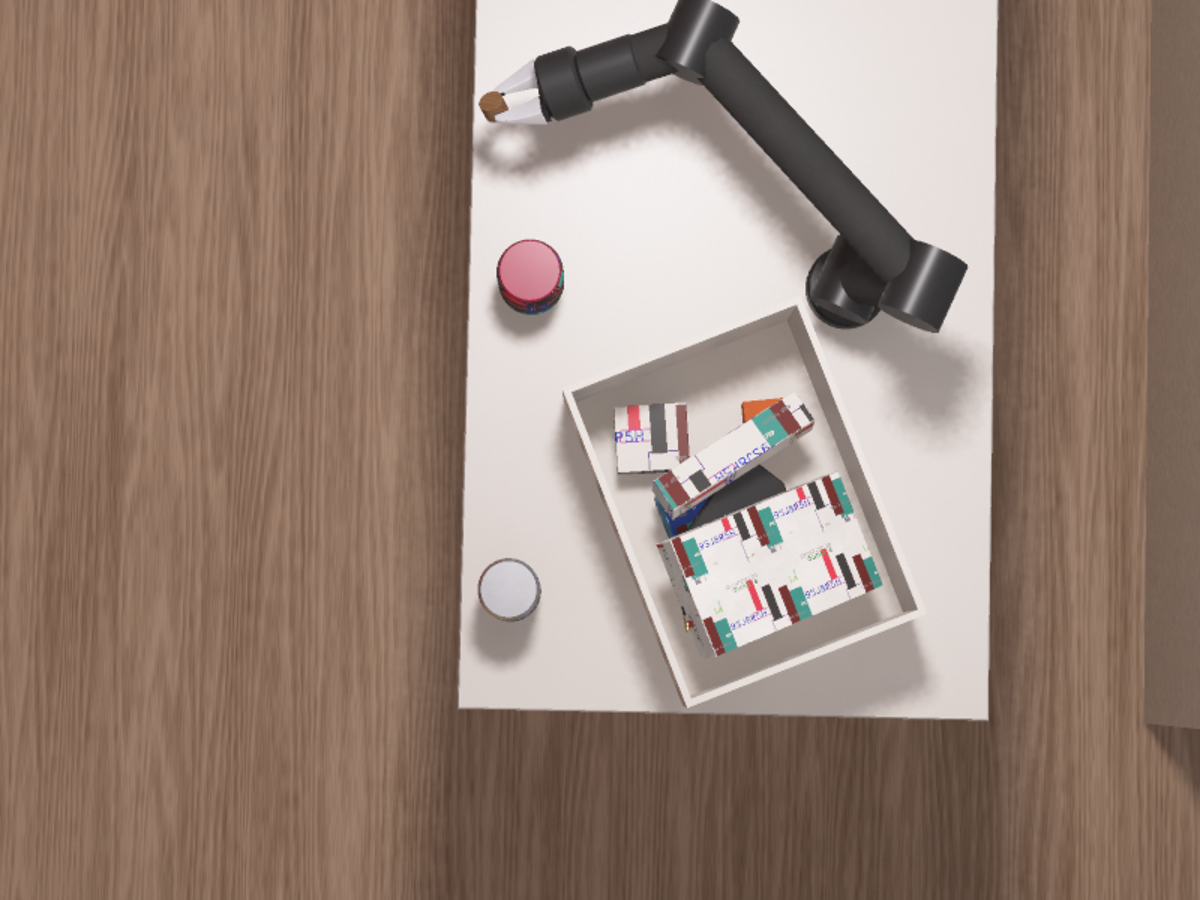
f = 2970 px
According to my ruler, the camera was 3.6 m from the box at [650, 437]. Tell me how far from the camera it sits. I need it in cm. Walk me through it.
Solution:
Distance from the camera = 360.0 cm (from the question)
Answer: 360.0 cm
